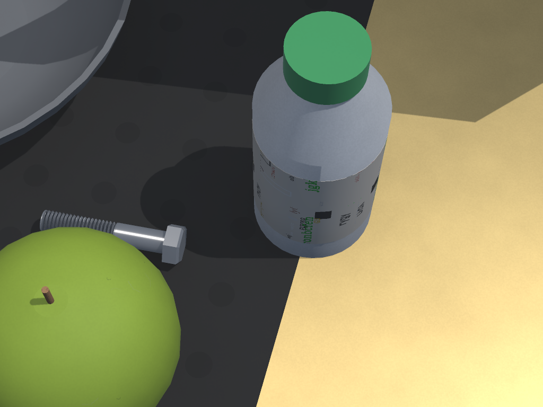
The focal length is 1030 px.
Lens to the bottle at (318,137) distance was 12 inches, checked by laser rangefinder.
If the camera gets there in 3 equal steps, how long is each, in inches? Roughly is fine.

4

